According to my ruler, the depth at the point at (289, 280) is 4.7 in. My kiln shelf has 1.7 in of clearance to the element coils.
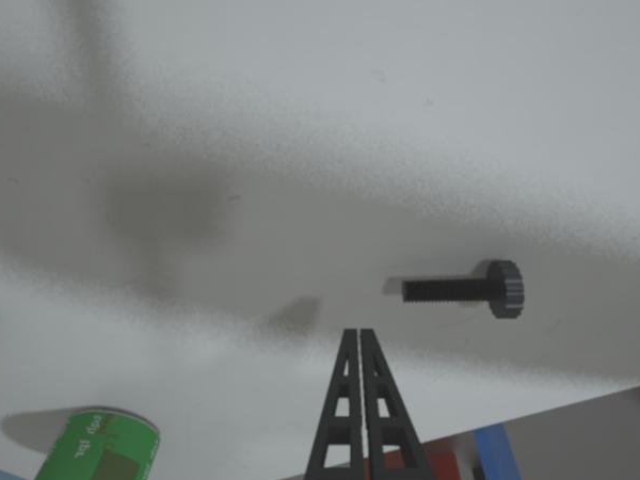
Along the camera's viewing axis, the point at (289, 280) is 4.7 in out.
